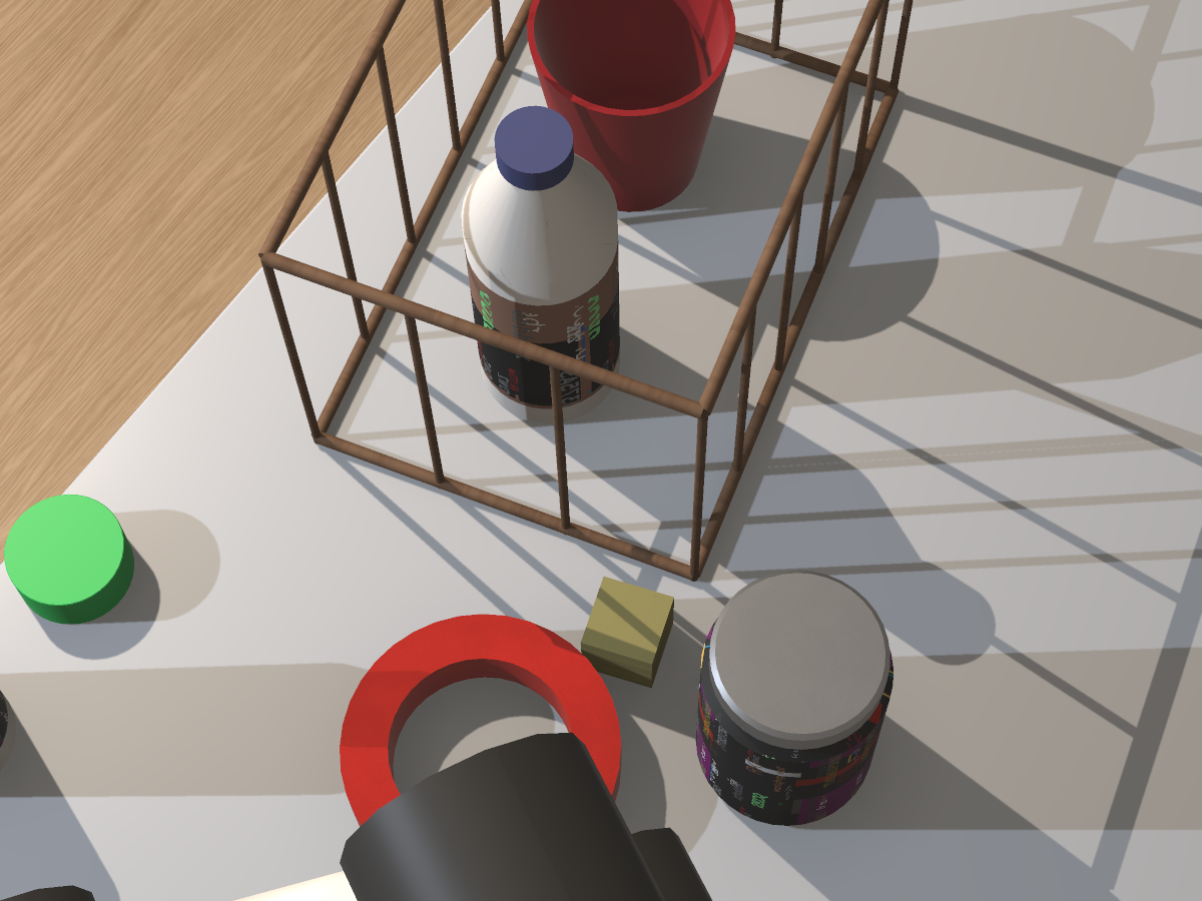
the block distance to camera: 101.1 cm
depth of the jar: 91.1 cm
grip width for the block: 3.3 cm
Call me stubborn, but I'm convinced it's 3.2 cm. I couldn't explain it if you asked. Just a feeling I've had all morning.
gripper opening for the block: 3.3 cm
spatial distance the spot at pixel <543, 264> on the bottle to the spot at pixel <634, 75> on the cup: 20.8 cm
